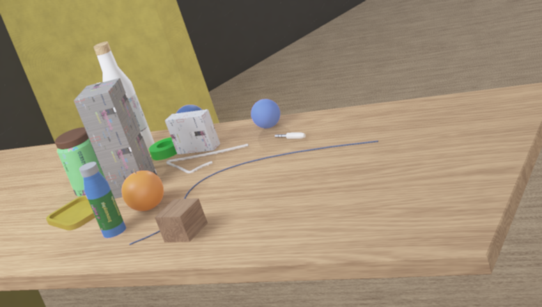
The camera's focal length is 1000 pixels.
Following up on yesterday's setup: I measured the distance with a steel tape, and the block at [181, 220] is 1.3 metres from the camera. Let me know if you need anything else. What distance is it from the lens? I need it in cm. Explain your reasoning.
Distance ~ 130.0 cm (your figure)
So the depth is 130.0 cm.
